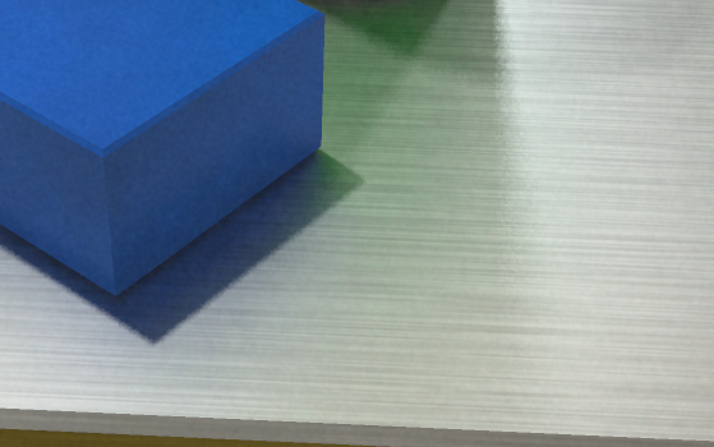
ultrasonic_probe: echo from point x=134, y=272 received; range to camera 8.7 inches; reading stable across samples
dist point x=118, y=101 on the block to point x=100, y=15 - 0.9 inches
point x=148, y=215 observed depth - 8.6 inches
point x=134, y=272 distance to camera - 8.7 inches
